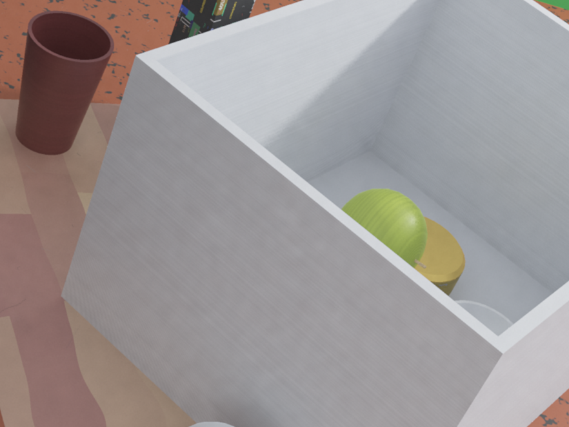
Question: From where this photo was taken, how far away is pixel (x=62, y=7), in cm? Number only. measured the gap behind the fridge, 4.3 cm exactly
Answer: 124.9

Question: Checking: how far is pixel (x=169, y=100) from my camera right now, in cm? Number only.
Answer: 81.5

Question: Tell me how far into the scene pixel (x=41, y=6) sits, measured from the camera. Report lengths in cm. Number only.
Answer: 123.8

